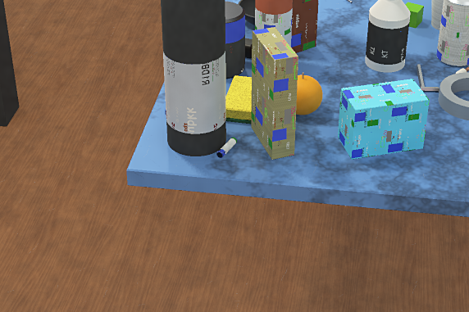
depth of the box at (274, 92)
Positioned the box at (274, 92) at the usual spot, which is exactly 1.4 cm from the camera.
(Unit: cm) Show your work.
1.4 cm can't be right, so I'll go by the picture.
Actual span ≈ 19.1 cm
Edge pixels: (273, 159), (275, 27)
Span in the image = sqrt((275 - 273)^2 + (159 - 27)^2) = 132 px
Focal length ≈ 980 px
Distance from the camera = focal length * actual span / span in the image = 980 * 19.1 / 132 = 141.8 cm
